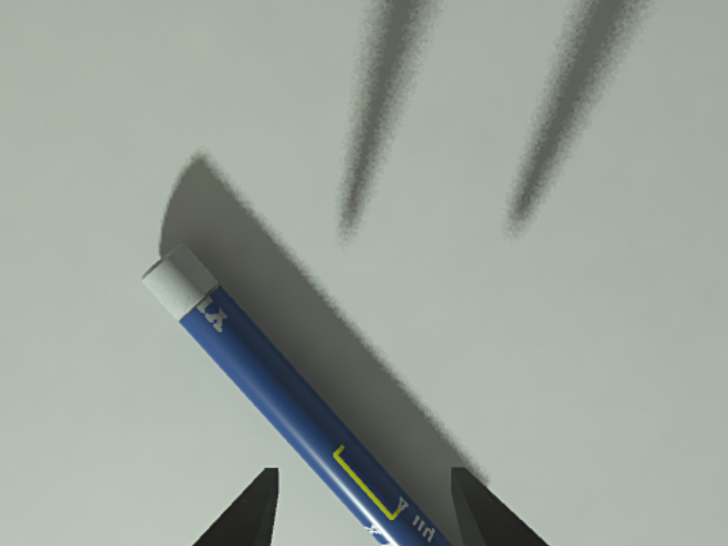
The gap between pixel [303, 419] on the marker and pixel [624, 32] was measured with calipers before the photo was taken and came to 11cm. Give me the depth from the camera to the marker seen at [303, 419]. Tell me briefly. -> Depth: 15cm.
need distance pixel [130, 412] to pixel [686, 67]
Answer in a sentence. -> It comes to 15cm.
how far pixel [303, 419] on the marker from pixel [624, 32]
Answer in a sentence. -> I'll go with the given 11cm.
